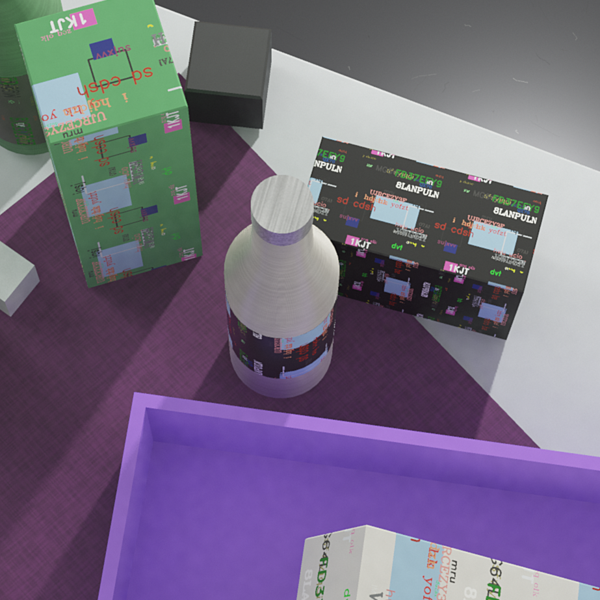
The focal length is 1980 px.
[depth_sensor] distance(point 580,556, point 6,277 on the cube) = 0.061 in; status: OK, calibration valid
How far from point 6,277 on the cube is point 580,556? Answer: Roughly 14.3 in. The 0.061 in figure must have the wrong number or unit.
